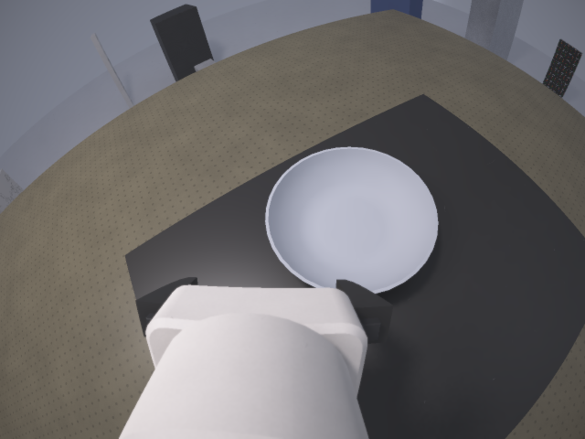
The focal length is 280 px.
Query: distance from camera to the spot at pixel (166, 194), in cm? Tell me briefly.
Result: The depth of the spot at pixel (166, 194) is 36.2cm.
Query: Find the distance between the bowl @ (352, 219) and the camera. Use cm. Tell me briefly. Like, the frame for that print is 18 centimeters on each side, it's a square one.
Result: The z-distance from the camera to the bowl @ (352, 219) is 29.7cm.
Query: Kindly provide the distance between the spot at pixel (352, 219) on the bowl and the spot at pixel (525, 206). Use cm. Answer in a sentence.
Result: A string stretched from the spot at pixel (352, 219) on the bowl to the spot at pixel (525, 206) would measure 24.2cm.
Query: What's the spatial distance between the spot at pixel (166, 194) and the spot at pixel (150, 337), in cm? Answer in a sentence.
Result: The segment joining the spot at pixel (166, 194) and the spot at pixel (150, 337) has a length of 31.3cm.
